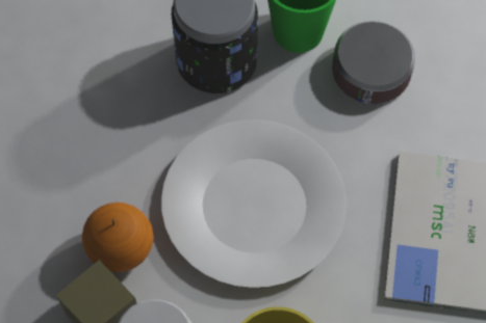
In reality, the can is 85 mm wide.
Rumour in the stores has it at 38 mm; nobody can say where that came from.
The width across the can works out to 85 mm.
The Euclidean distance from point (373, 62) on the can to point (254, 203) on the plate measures 192 mm.
